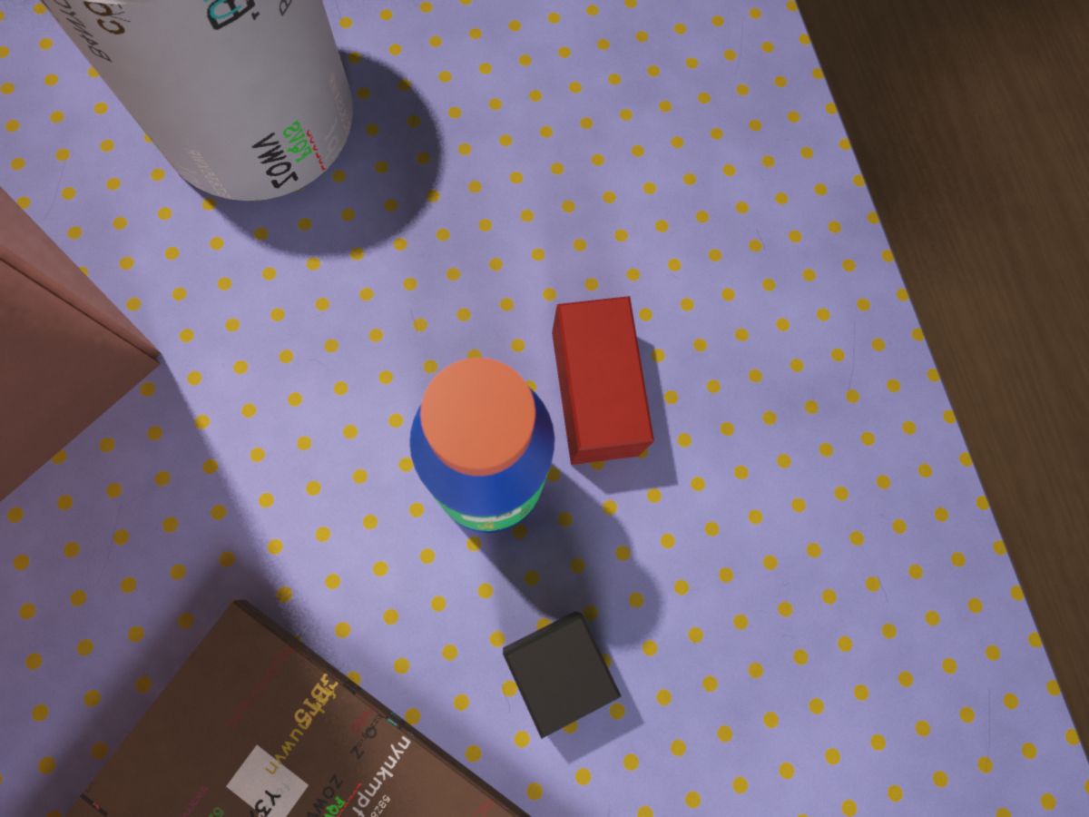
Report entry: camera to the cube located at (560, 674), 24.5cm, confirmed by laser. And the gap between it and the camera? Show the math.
Depth ≈ 24.5 cm (your figure)
So the depth is 24.5 cm.
